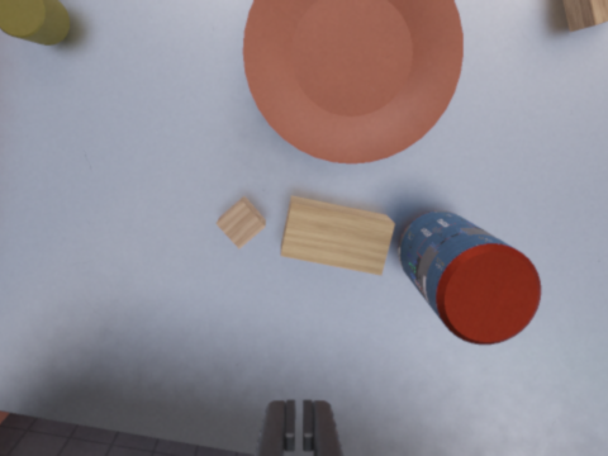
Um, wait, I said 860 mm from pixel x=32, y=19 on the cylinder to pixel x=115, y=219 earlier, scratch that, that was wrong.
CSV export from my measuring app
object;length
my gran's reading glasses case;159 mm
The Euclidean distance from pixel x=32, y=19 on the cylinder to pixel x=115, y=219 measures 155 mm.
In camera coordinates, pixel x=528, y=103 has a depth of 440 mm.
